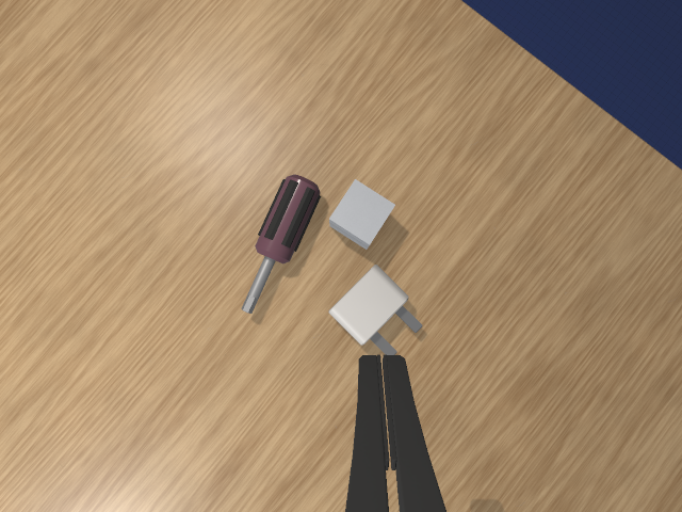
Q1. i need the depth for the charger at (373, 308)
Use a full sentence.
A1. Seen from the camera, the charger at (373, 308) lies at a depth of 260 mm.

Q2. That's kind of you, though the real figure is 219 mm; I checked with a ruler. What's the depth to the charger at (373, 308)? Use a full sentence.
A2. The range from the camera to the charger at (373, 308) is 219 mm.

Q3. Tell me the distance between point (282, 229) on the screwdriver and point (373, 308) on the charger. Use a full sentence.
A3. A string stretched from point (282, 229) on the screwdriver to point (373, 308) on the charger would measure 59 mm.

